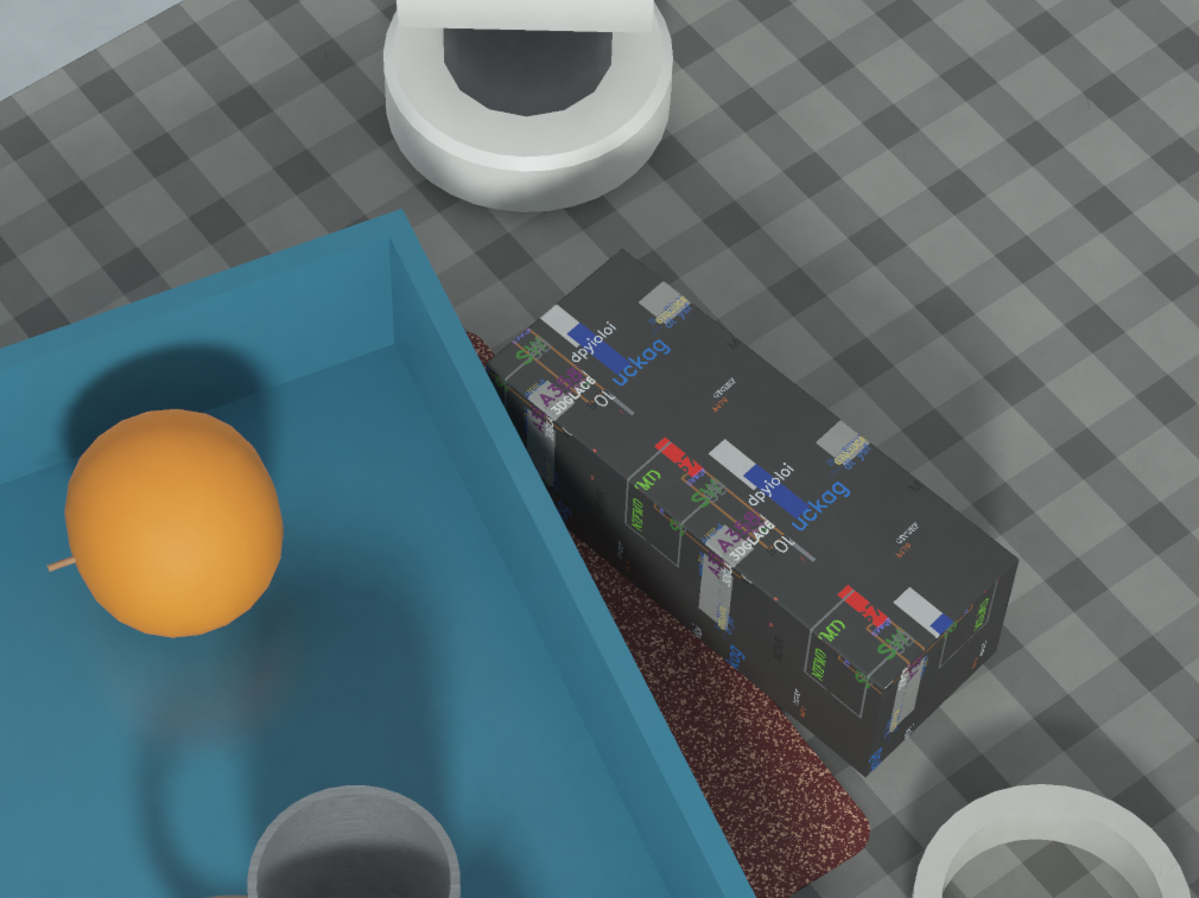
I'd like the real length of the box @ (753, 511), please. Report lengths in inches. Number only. 7.9
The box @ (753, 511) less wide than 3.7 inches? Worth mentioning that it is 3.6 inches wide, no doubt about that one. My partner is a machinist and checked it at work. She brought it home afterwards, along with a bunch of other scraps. yes
